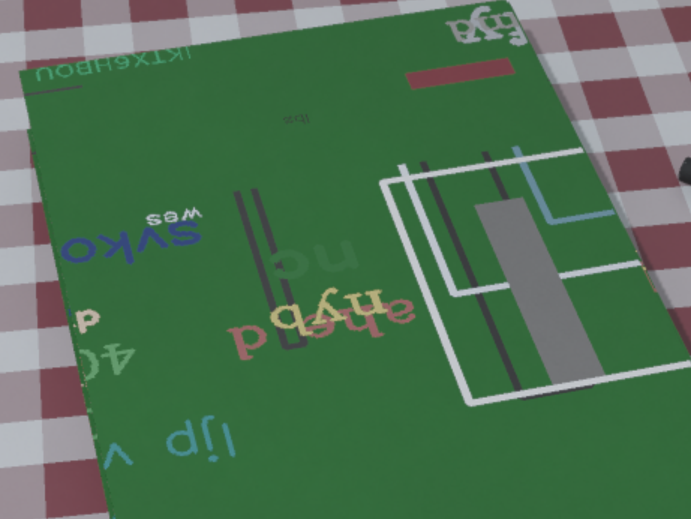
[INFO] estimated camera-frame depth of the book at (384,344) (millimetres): 409
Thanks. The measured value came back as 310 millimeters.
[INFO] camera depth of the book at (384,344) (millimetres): 310
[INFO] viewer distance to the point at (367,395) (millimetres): 302
